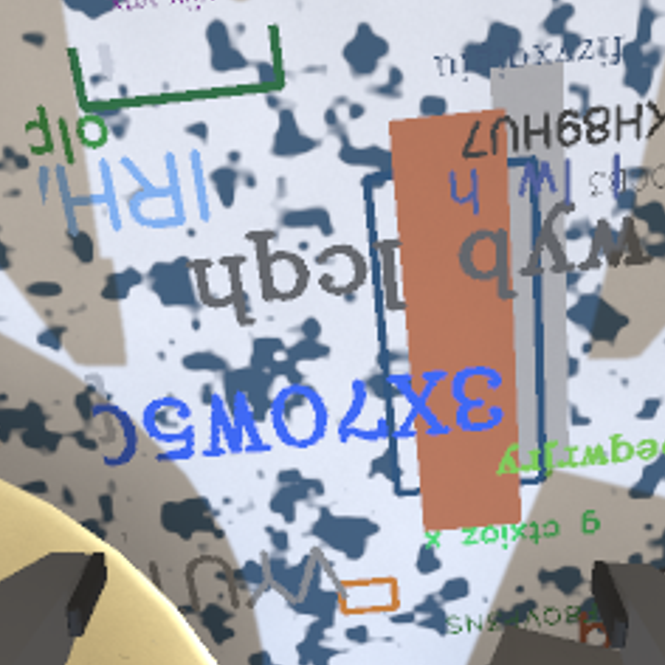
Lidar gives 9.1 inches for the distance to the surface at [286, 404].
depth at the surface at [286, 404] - 9.1 inches
